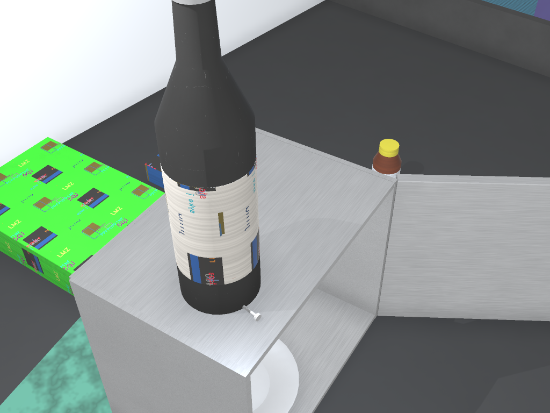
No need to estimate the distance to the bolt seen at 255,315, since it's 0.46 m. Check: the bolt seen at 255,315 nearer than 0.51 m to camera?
Yes

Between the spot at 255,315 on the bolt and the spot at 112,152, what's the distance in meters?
0.53 m

